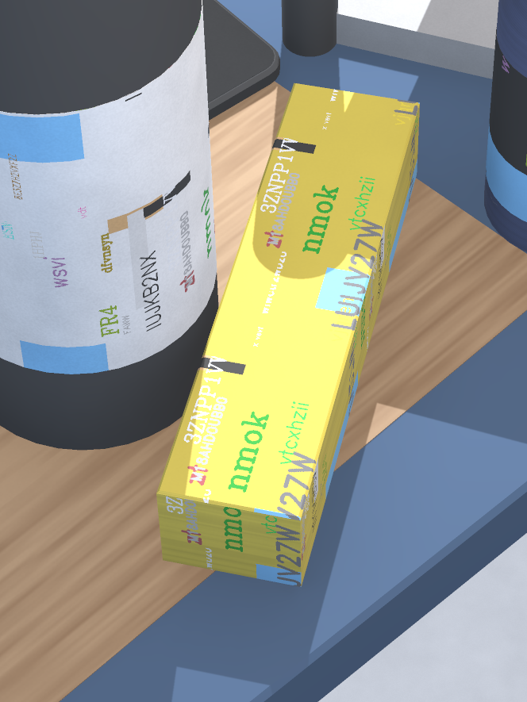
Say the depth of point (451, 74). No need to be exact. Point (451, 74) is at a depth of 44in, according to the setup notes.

44in

